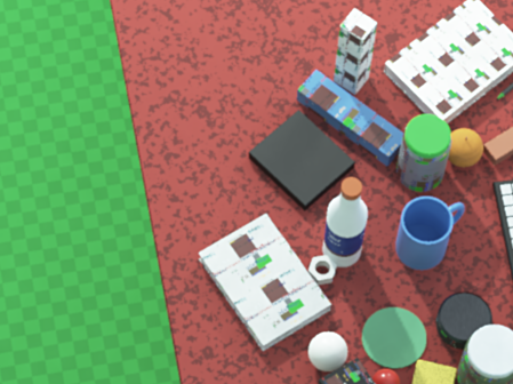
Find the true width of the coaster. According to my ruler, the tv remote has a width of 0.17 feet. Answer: 0.3 feet.
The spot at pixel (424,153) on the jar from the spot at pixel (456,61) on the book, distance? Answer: 0.8 feet.
